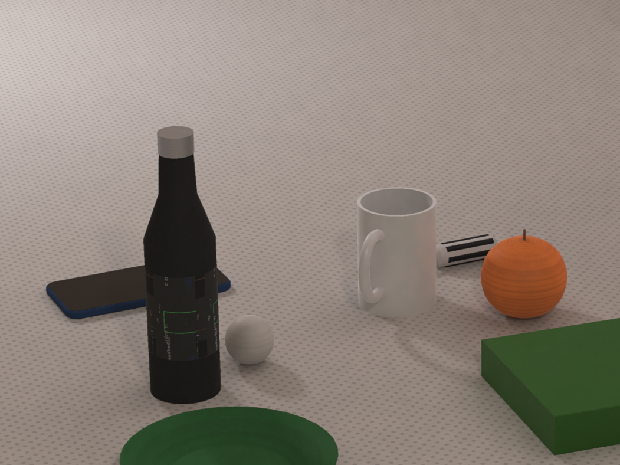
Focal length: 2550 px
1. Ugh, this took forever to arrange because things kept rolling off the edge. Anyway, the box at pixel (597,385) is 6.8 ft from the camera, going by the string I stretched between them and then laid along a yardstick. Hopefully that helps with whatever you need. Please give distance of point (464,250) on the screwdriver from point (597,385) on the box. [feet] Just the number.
1.1
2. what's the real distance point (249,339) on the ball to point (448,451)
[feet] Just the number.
0.7
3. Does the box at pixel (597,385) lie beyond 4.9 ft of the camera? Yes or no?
Yes
